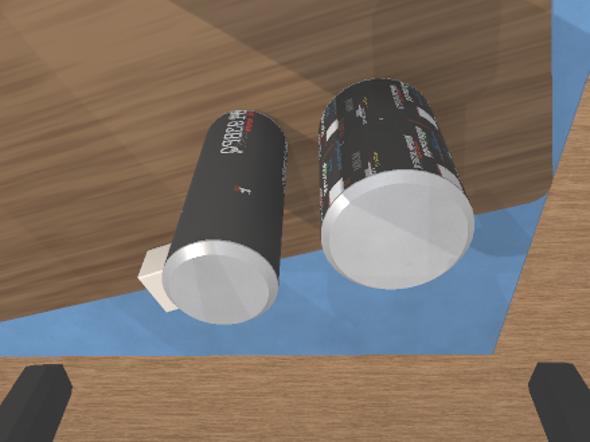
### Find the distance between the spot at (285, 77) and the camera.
Along the camera's viewing axis, the spot at (285, 77) is 313mm out.

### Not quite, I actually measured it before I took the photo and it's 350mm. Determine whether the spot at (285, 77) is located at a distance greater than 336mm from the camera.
Yes.

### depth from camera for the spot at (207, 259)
The spot at (207, 259) has a depth from the camera of 251mm.

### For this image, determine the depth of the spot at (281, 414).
The spot at (281, 414) is at a depth of 1822mm.

